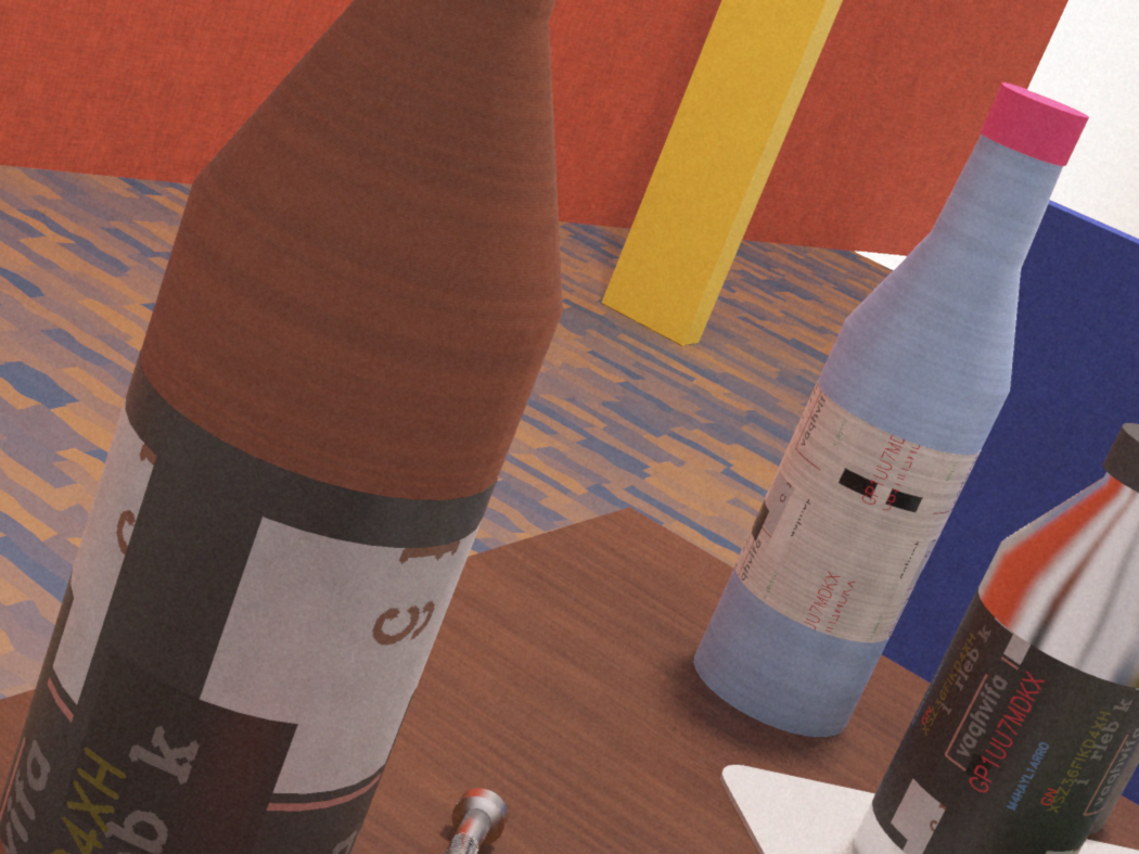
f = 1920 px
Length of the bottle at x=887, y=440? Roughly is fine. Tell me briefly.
23 centimeters end to end.
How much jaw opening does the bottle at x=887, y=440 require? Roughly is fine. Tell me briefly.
Something like 6 centimeters.
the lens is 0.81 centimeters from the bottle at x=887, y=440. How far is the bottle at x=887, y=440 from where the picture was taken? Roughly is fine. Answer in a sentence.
I think there's been a mix-up: it looks like 64 centimeters, not 0.81 centimeters.
